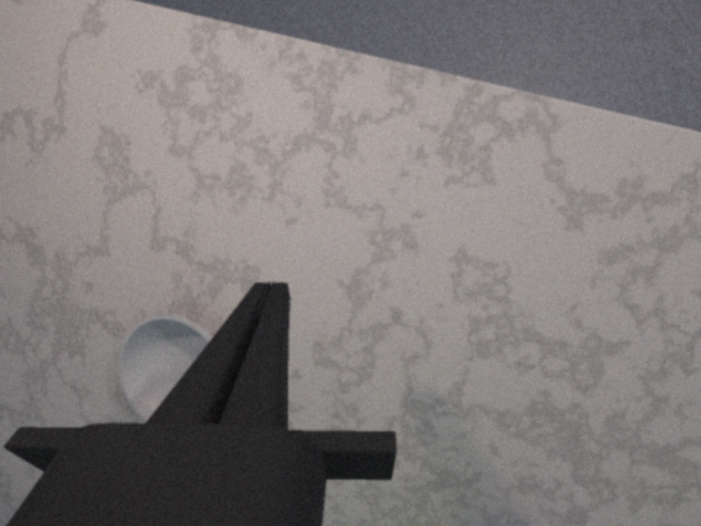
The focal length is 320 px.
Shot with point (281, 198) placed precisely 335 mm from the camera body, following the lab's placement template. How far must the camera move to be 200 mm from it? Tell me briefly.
It works out to 135 mm.
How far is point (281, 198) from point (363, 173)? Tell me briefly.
Straight line: 90 mm.
